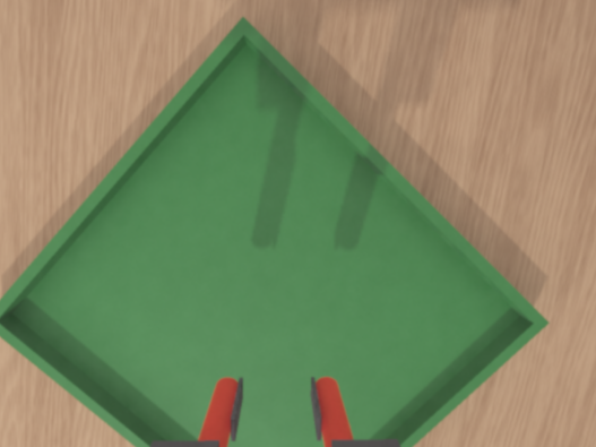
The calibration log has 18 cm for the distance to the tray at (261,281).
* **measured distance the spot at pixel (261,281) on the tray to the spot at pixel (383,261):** 6.2 cm
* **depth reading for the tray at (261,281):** 18 cm
